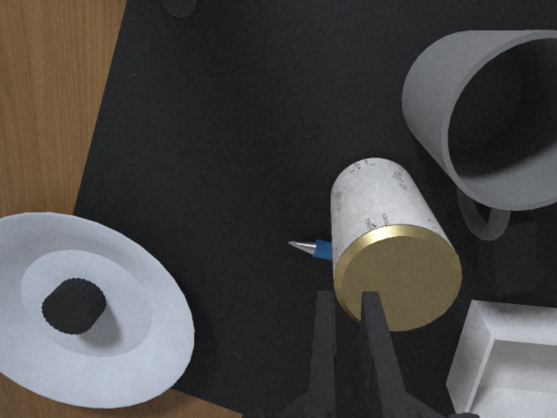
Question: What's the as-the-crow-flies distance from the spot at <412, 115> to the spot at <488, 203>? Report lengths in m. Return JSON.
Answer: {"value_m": 0.081}

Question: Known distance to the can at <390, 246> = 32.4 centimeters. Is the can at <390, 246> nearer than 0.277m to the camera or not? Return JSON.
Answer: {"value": false}

